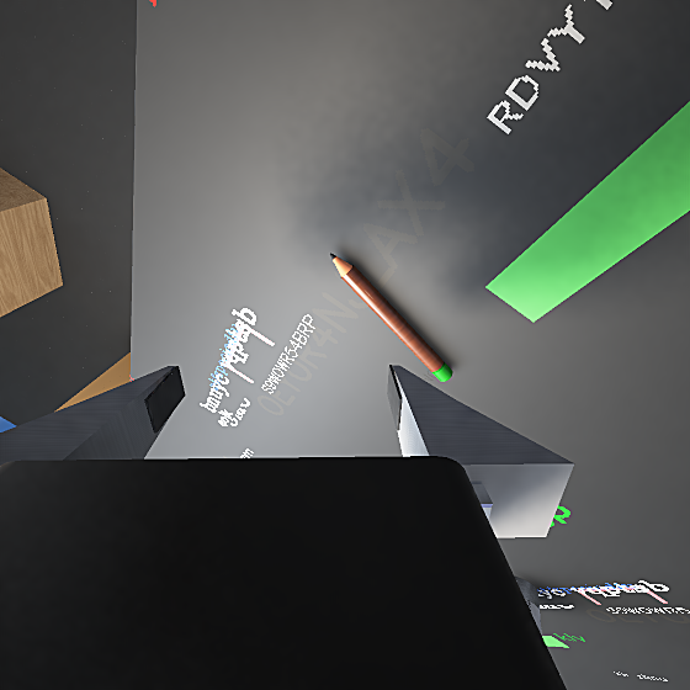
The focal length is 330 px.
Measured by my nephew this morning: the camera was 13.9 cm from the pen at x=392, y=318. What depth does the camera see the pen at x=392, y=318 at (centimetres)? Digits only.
13.9
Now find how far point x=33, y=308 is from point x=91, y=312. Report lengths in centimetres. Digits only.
41.8
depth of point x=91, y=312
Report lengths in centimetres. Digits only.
140
